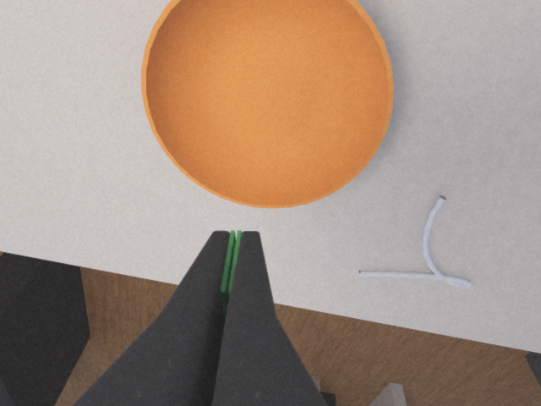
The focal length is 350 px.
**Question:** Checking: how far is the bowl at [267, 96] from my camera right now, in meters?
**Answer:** Estimated at 0.26 meters.

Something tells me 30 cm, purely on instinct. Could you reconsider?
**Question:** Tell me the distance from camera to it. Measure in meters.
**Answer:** It's 0.26 meters away.

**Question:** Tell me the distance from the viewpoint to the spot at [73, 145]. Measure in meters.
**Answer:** I'd say 0.303 meters.

